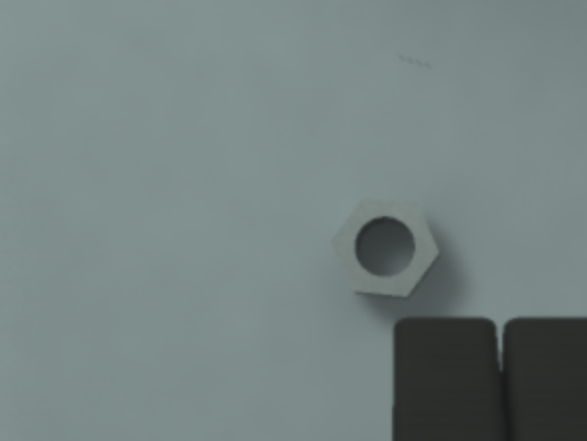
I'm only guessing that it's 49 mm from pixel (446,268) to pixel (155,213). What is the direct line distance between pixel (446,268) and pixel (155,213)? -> about 42 mm
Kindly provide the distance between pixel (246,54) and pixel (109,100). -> about 21 mm
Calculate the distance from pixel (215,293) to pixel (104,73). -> about 36 mm
